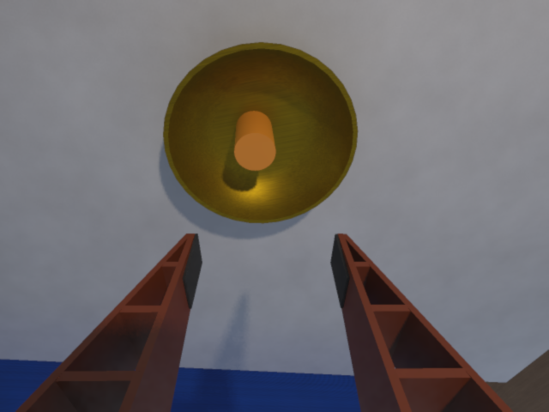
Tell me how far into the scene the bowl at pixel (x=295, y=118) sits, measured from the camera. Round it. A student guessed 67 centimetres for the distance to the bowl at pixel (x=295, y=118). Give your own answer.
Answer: 22 centimetres
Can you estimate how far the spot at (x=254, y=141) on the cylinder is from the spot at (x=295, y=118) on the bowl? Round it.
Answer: 5 centimetres
